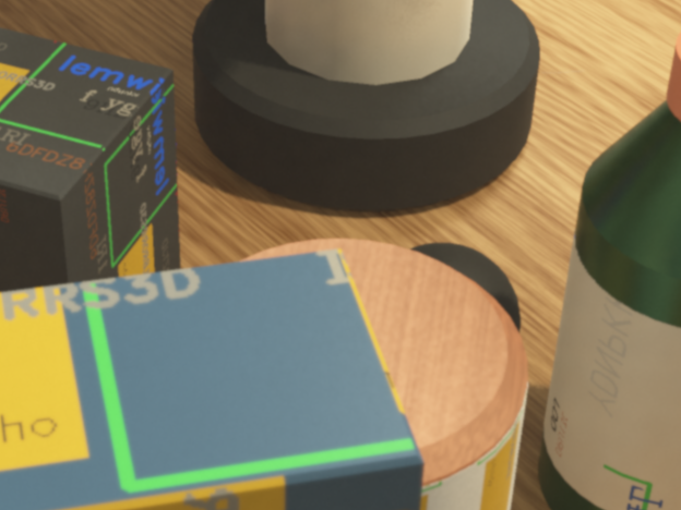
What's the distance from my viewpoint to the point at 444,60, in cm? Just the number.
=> 52.4
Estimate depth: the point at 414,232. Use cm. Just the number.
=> 51.6
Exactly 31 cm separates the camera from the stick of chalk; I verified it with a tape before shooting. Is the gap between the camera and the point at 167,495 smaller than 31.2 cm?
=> Yes
